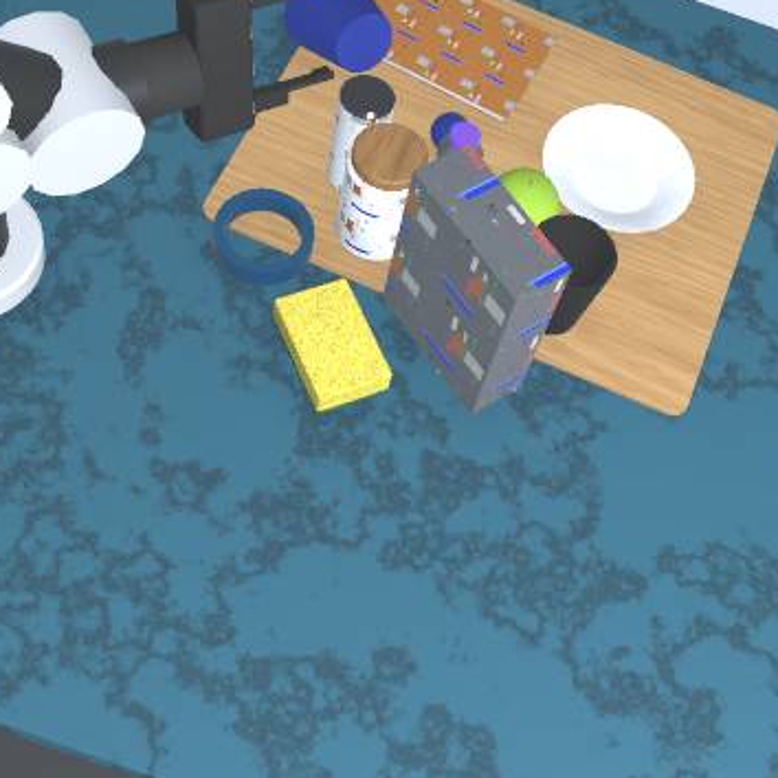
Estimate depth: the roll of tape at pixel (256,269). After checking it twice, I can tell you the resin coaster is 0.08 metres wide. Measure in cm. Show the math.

Real size ≈ 9.4 cm
Endpoints: (214, 237), (313, 237)
Size in pixels = 313 - 214 = 99 px
Focal length ≈ 1520 px
Depth = focal length * real size / size in pixels = 1520 * 9.4 / 99 = 144.3 cm
